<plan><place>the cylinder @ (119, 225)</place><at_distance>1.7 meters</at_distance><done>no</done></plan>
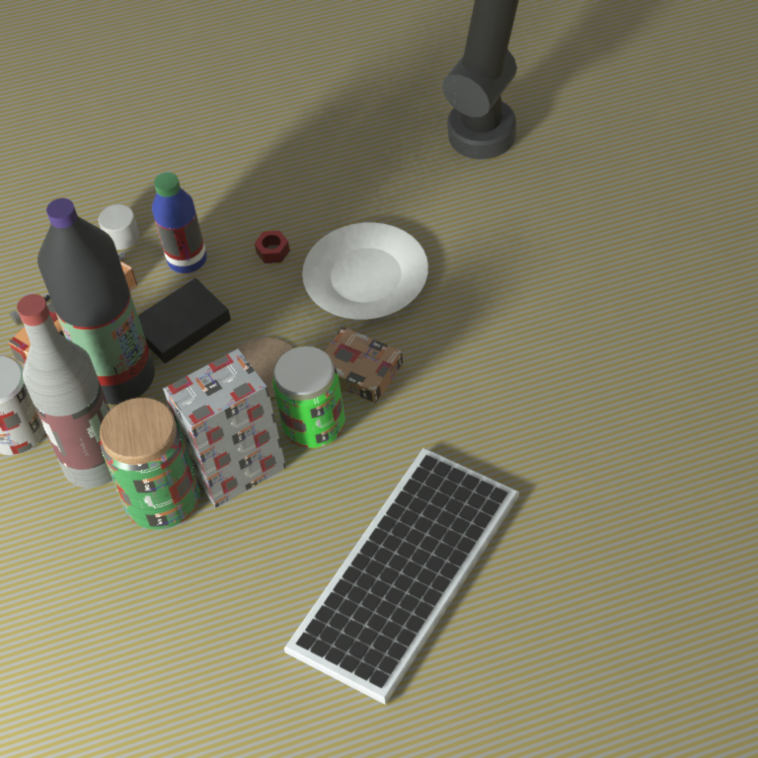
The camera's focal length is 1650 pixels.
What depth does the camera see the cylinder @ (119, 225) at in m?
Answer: 2.14 meters
